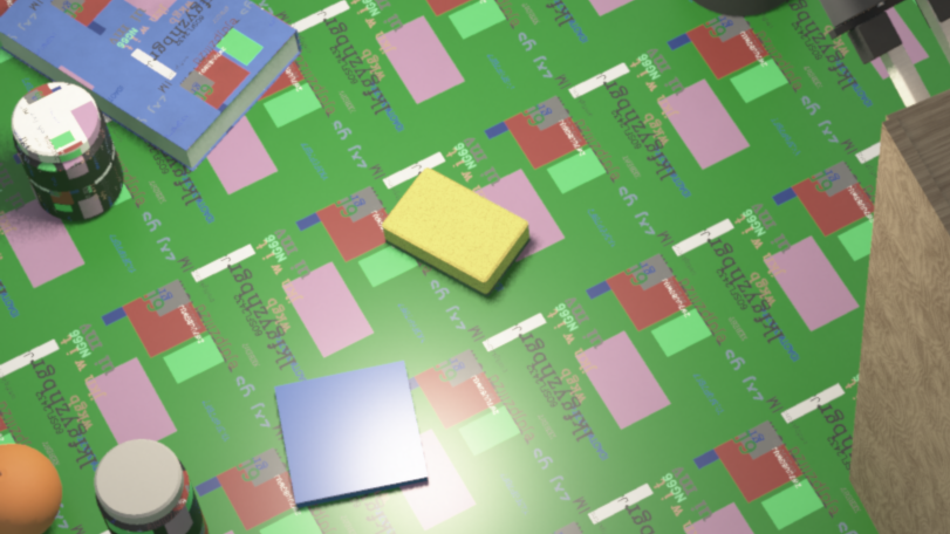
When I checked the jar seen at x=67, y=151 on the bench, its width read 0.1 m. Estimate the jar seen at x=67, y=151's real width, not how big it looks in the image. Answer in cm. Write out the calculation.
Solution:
True span = 10.0 cm, as given
So the width is 10.0 cm.
